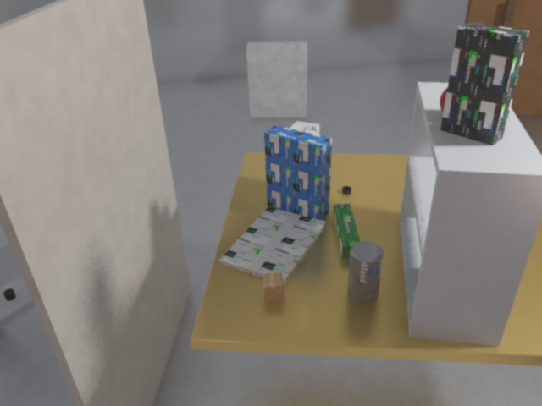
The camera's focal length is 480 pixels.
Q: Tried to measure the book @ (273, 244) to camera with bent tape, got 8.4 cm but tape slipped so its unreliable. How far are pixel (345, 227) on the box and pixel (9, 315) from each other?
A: roughly 144.8 cm
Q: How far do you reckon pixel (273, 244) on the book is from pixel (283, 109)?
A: roughly 240 cm
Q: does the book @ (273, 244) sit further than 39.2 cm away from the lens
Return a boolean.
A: true
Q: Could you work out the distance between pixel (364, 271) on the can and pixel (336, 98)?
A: roughly 298.2 cm
